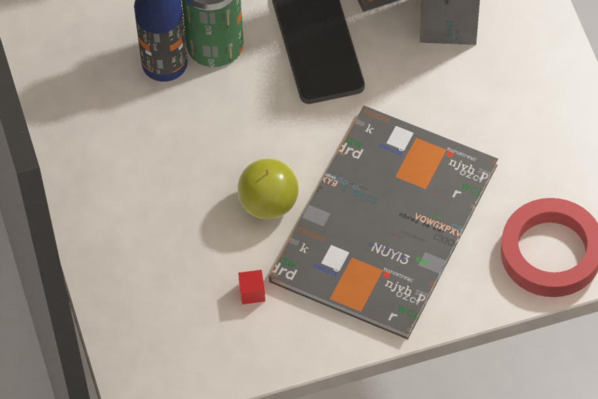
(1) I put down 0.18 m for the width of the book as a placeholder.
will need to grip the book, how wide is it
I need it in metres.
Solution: 0.17
